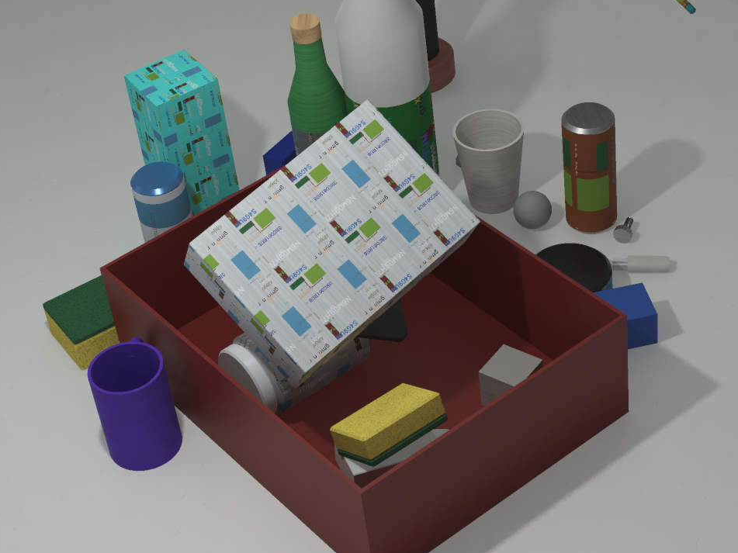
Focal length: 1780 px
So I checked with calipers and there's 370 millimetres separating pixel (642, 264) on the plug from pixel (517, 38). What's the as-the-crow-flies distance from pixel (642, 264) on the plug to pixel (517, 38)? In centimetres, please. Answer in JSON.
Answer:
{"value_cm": 37}
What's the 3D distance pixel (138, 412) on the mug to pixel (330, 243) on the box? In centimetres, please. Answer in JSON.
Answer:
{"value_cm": 19}
